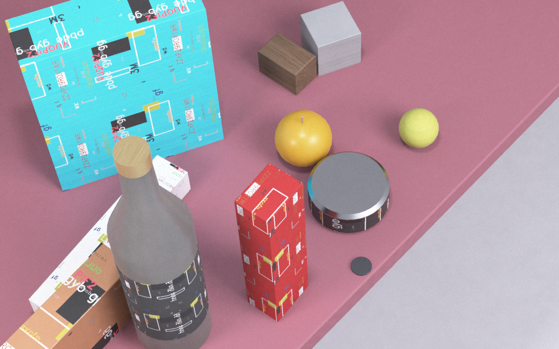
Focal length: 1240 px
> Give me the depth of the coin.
4.1 ft
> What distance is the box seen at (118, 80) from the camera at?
4 ft
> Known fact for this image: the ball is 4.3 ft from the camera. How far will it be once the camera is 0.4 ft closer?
3.9 ft
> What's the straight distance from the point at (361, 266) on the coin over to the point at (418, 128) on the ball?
0.5 ft
